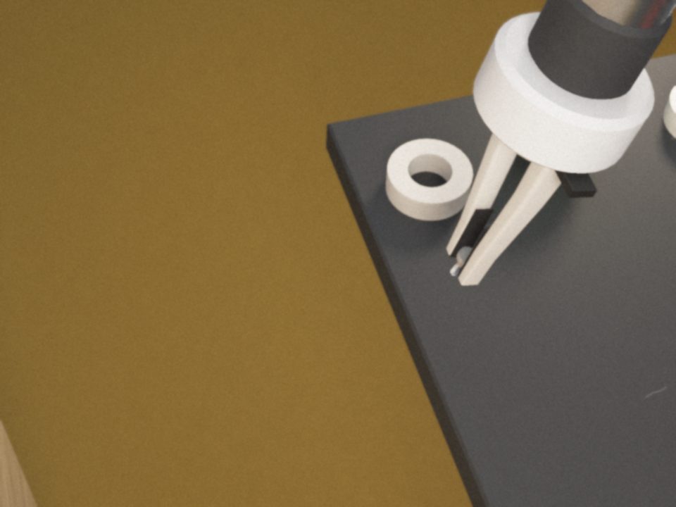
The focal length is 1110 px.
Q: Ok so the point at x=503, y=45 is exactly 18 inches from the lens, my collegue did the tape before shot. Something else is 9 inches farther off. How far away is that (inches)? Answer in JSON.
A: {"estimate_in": 27}
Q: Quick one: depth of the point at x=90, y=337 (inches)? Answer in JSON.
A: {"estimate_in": 57}
